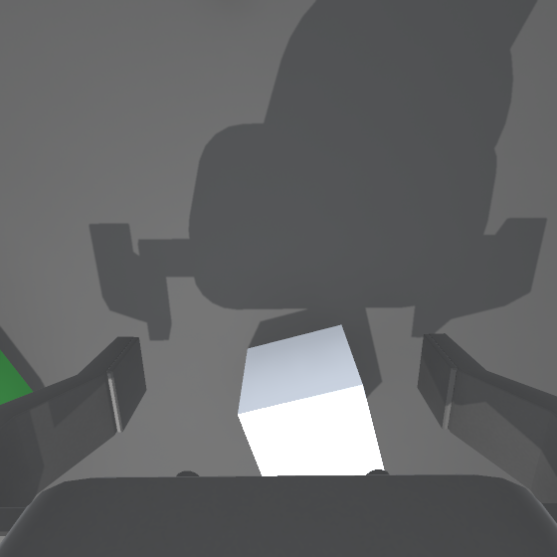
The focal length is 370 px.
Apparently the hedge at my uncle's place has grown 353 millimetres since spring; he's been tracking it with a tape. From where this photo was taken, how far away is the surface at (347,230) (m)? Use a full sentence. Seen from the camera, the surface at (347,230) lies at a depth of 0.145 m.
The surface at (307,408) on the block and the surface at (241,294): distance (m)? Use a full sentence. As the crow flies, the surface at (307,408) on the block to the surface at (241,294) is 0.055 m.
